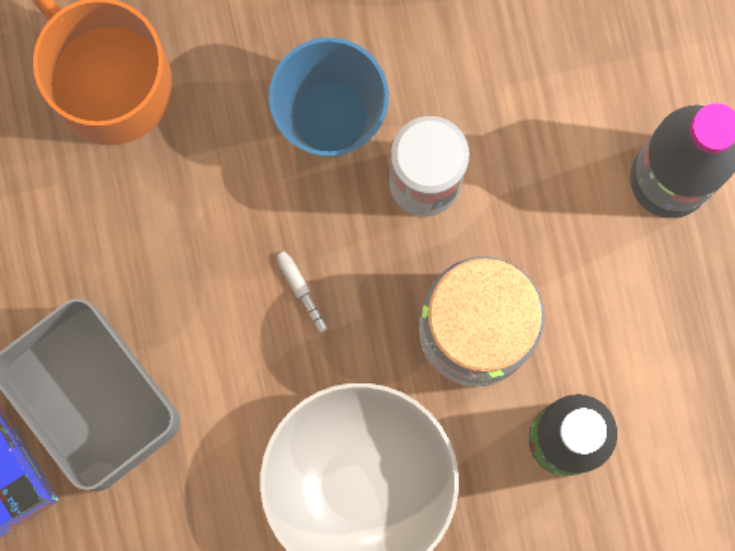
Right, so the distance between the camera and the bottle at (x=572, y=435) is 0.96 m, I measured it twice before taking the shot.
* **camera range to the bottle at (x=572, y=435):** 0.96 m
